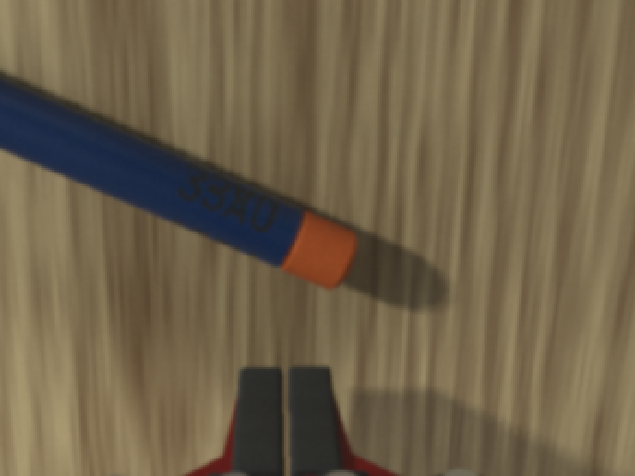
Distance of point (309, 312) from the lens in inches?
Measured from the camera, point (309, 312) is 5.6 inches away.
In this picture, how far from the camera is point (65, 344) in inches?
The distance from the camera to point (65, 344) is 5.6 inches.
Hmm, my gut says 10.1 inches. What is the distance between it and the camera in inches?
The distance between the lens and point (65, 344) is 5.6 inches.
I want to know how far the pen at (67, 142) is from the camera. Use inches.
The pen at (67, 142) sits 4.7 inches from the camera.
